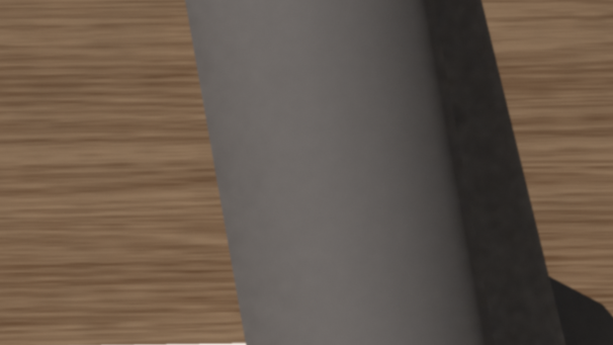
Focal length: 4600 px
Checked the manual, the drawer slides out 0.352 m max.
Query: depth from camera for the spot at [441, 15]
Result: 1.05 m.
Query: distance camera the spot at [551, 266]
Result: 2.97 m.
